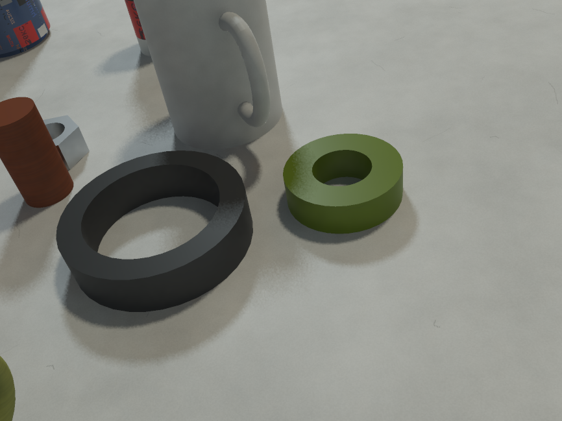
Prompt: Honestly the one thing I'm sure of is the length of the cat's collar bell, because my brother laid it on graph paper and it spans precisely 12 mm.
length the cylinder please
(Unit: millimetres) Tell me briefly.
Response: 68 mm, roughly.

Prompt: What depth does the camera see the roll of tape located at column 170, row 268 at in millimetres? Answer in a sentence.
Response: The roll of tape located at column 170, row 268 sits about 268 mm away.

